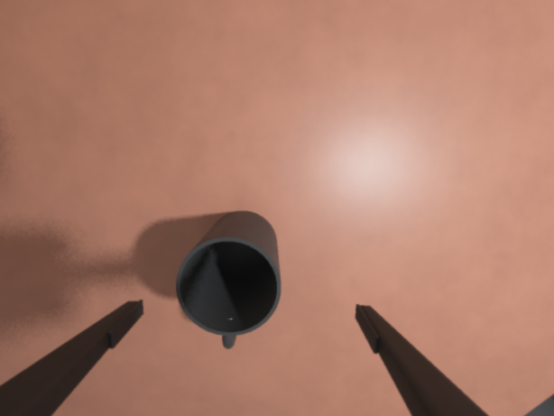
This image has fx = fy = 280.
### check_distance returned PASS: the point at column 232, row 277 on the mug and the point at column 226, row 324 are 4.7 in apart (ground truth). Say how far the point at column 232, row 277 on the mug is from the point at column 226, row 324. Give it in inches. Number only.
4.7

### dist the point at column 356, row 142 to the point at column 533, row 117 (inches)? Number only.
10.2

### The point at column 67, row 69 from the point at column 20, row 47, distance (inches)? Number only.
2.6

